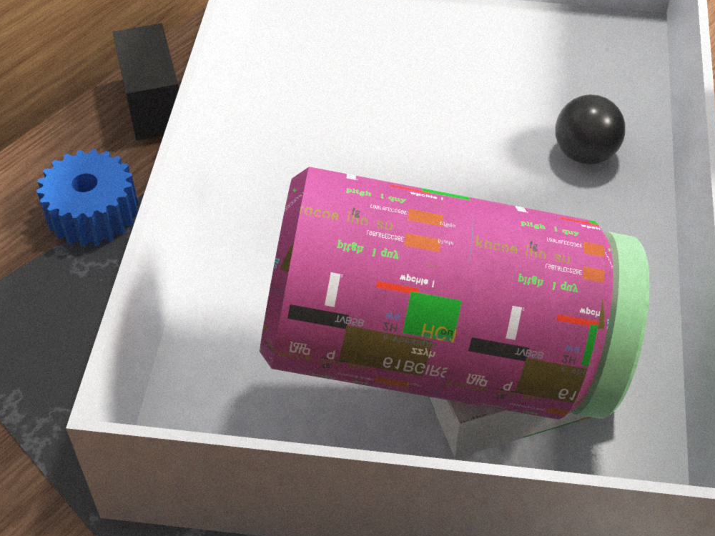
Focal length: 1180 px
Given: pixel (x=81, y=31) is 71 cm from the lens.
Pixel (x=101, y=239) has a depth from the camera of 45 cm.
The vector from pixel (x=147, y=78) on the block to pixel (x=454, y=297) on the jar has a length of 20 cm.
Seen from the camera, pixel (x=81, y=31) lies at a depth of 71 cm.
